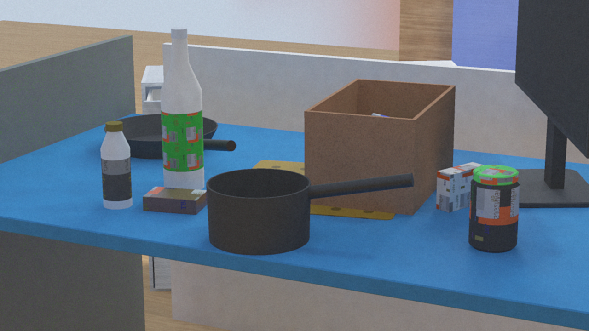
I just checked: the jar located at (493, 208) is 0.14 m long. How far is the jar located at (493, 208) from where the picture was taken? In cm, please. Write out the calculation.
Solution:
Physical span: about 14.0 cm (your figure)
Endpoints: (492, 252), (495, 165)
Span in the image = sqrt((495 - 492)^2 + (252 - 165)^2) = 87 px
Focal length: about 1170 px
Distance = focal length * physical span / span in the image = 1170 * 14.0 / 87 = 188.3 cm
